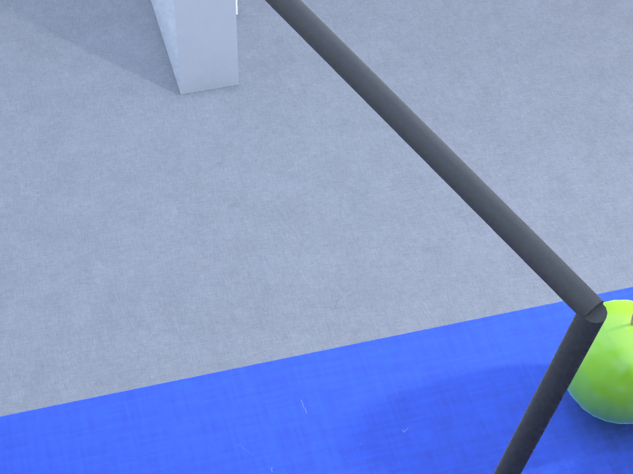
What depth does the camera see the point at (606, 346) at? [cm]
Around 94.8cm

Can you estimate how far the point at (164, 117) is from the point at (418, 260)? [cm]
Around 51.2cm

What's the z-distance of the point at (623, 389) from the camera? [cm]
Around 94.5cm

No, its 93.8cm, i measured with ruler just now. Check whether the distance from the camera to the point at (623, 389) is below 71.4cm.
No

